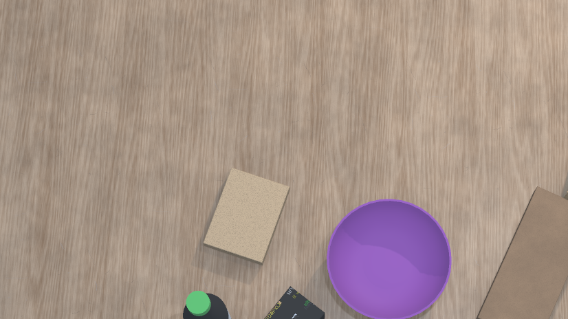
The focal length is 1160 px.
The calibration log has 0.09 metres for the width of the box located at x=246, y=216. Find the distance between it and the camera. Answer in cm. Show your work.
True size = 9.0 cm, as given
Edges: (217, 205), (276, 227)
Apparent size = √((276 - 217)² + (227 - 205)²) = 63 px
Distance from the camera = focal length × true size / apparent size = 1160 × 9.0 / 63 = 165.7 cm
